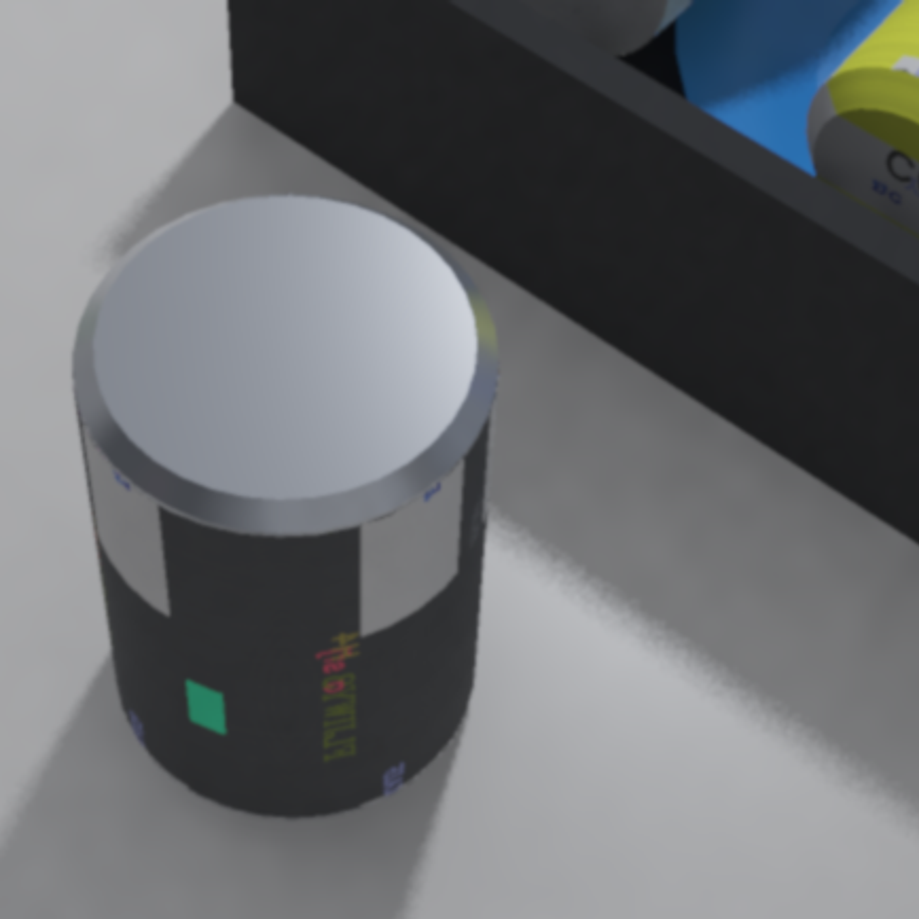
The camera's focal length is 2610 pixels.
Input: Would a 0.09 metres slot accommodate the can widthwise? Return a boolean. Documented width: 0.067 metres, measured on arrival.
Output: True
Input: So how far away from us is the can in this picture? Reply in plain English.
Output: The can sits 0.41 metres from the camera.
